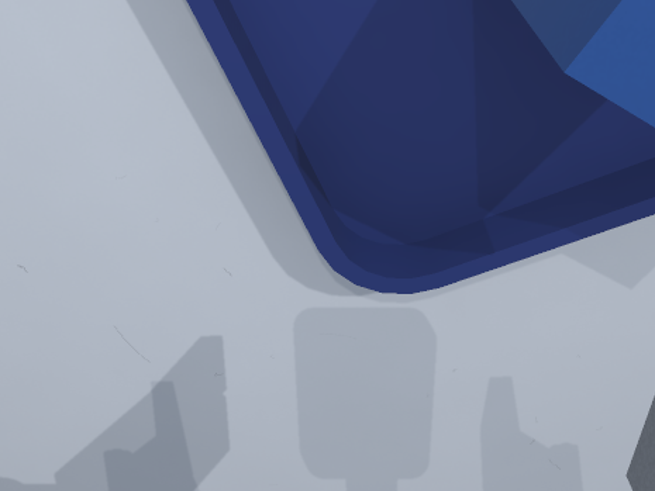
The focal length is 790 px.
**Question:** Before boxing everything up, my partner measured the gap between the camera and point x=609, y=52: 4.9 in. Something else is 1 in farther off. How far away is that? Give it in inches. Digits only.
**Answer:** 5.9

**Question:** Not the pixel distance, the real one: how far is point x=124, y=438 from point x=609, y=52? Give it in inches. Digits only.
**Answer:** 8.9

